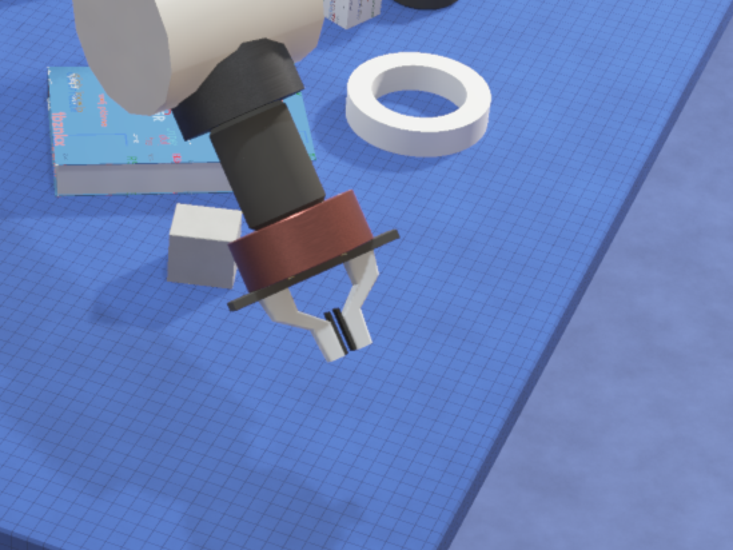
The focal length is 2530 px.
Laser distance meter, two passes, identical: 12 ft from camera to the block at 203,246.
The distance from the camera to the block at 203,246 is 12 ft.
